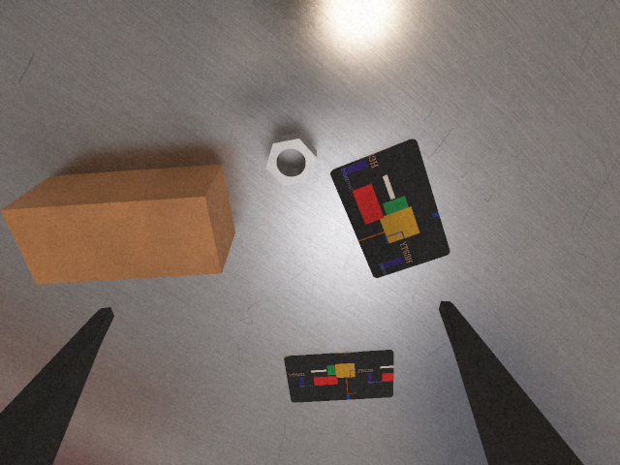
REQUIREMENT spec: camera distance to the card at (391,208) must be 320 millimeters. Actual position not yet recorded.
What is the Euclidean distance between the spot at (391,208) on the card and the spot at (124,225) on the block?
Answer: 155 millimeters.
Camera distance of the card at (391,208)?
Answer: 262 millimeters.
